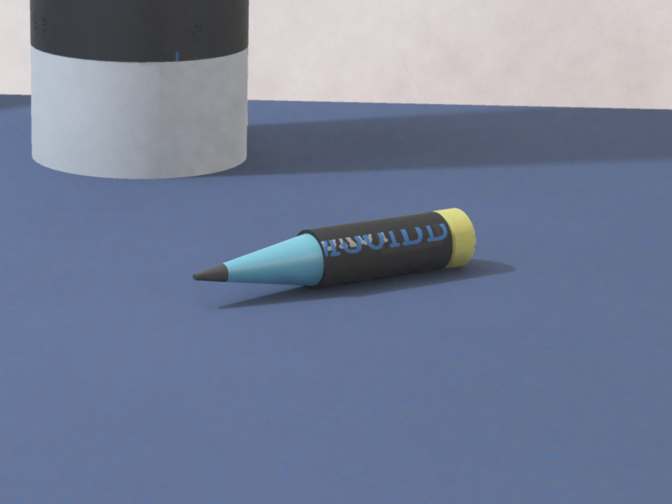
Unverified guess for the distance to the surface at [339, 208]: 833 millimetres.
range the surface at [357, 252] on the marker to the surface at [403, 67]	463 millimetres.
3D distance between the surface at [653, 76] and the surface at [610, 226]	386 millimetres.
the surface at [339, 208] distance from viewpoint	725 millimetres.
